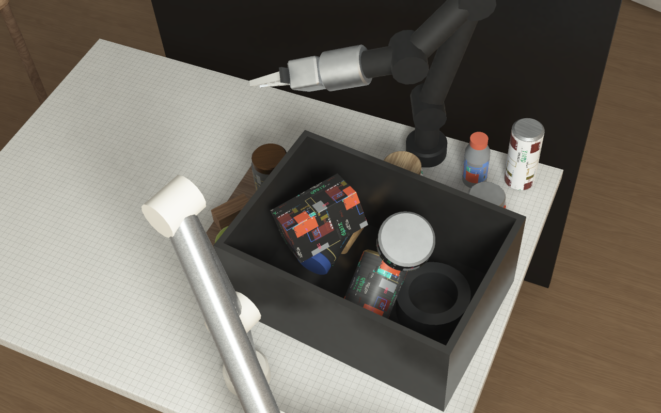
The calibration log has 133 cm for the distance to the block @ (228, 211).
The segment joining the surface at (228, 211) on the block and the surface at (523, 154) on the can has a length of 44 cm.
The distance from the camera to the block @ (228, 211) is 133 cm.
